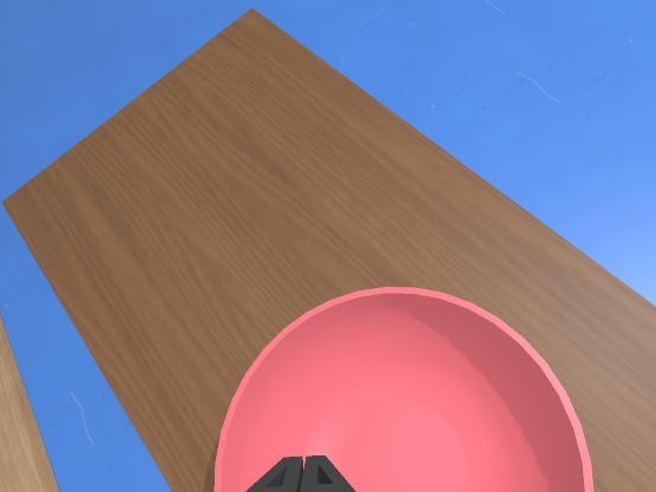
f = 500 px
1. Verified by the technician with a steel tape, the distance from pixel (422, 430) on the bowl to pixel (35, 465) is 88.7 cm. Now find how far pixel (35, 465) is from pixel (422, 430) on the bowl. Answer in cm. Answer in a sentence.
The 3D distance between pixel (422, 430) on the bowl and pixel (35, 465) comes to 88.7 cm.
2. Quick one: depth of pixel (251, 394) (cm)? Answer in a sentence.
The range from the camera to pixel (251, 394) is 19.5 cm.
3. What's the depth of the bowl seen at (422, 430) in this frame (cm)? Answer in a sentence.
The camera is separated from the bowl seen at (422, 430) by 20.4 cm.
